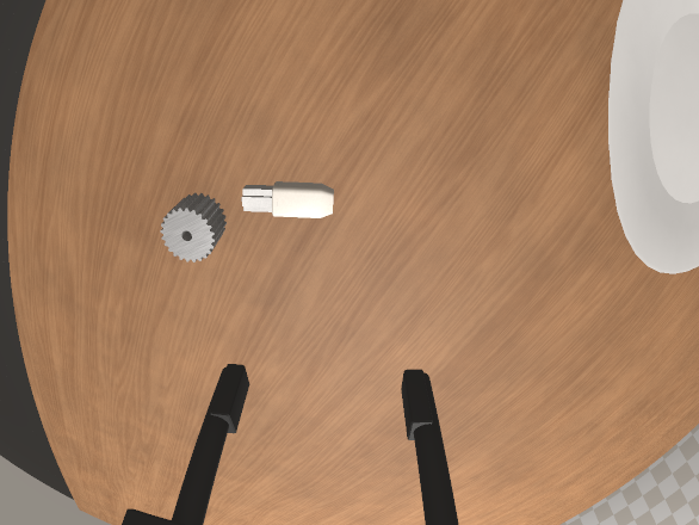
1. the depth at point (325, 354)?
228 millimetres
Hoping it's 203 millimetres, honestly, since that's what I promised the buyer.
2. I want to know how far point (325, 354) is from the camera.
228 millimetres
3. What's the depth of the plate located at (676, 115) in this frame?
141 millimetres
